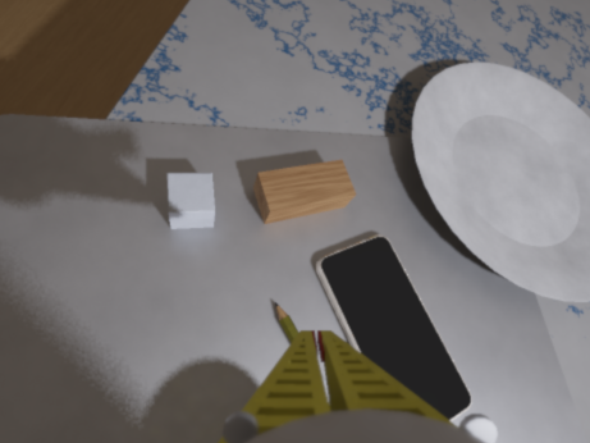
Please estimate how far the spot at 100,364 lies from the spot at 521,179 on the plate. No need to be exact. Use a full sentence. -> In the real scene, the spot at 521,179 on the plate and the spot at 100,364 are separated by 16 inches, point to point.
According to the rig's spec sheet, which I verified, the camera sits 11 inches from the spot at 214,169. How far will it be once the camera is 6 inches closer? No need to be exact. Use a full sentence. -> That comes to 5 inches.
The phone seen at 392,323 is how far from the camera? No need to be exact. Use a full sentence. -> The z-distance from the camera to the phone seen at 392,323 is 10 inches.
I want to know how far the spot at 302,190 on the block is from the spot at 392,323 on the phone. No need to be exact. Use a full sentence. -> As the crow flies, the spot at 302,190 on the block to the spot at 392,323 on the phone is 5 inches.
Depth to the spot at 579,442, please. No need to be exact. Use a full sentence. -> Along the camera's viewing axis, the spot at 579,442 is 11 inches out.
